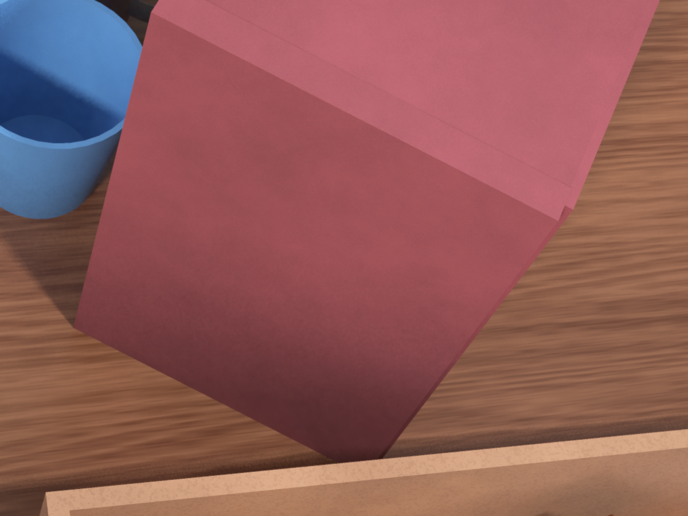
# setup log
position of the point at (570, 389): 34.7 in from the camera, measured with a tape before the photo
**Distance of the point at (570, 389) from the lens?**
34.7 in

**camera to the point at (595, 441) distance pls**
Approx. 28.8 in

